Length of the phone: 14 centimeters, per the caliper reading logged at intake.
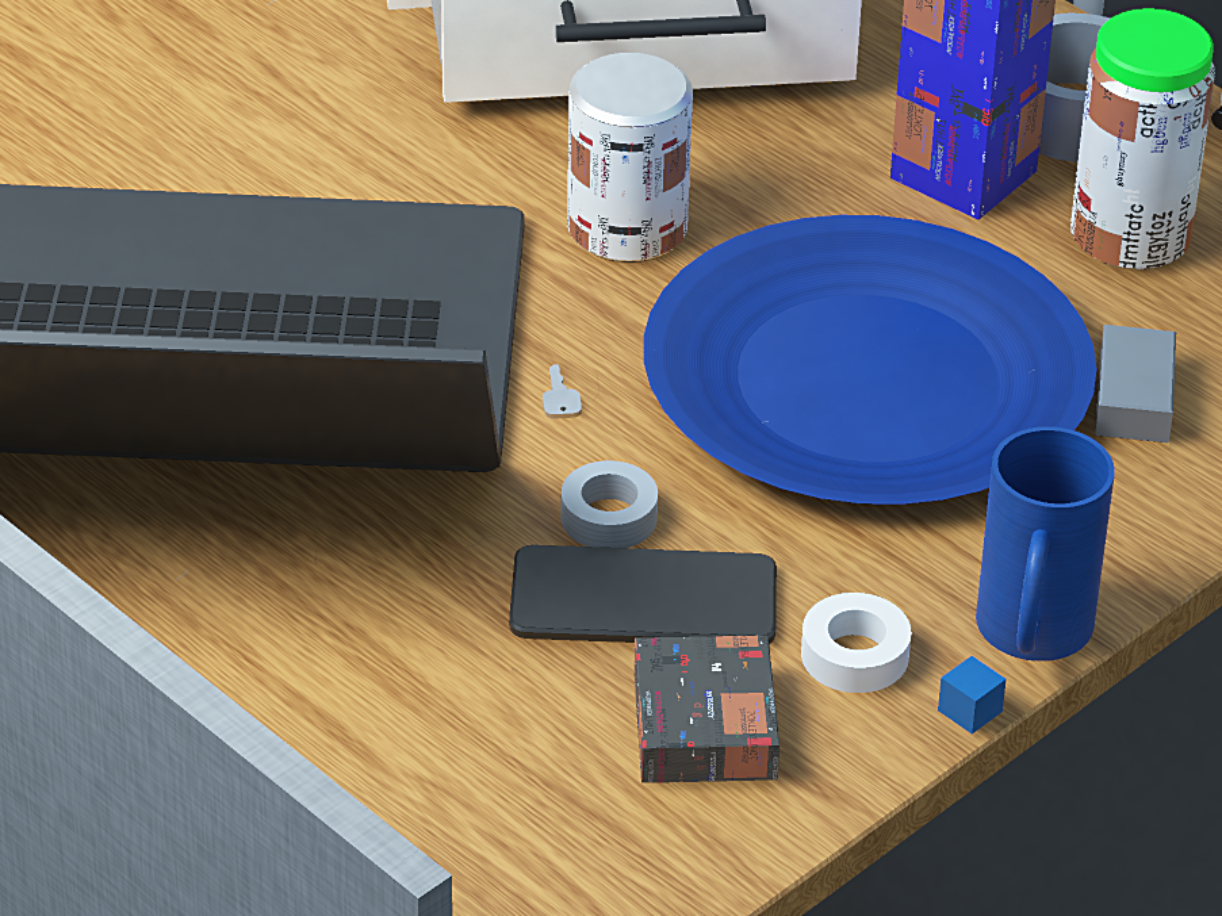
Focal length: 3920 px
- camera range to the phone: 208 centimeters.
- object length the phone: 14 centimeters.
